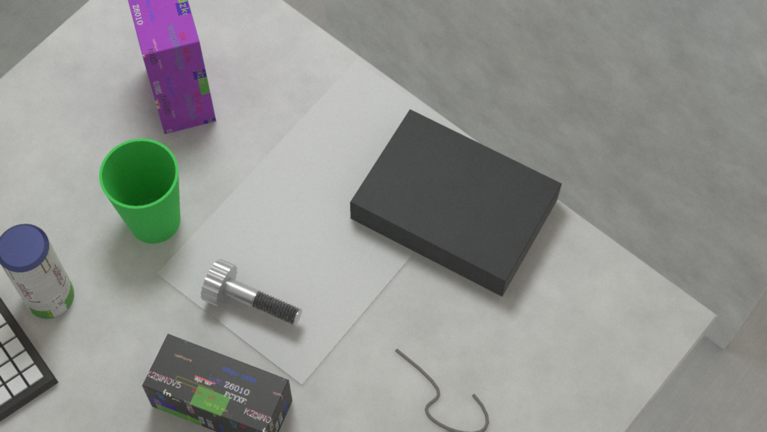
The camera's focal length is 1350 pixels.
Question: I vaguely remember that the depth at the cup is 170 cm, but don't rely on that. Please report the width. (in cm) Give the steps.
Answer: Distance ≈ 140.6 cm
Edges: (116, 210), (178, 167)
Size in the image = √((178 - 116)² + (210 - 167)²) = 75 px
Actual size = distance · size in the image / focal length = 140.6 · 75 / 1350 = 7.8 cm
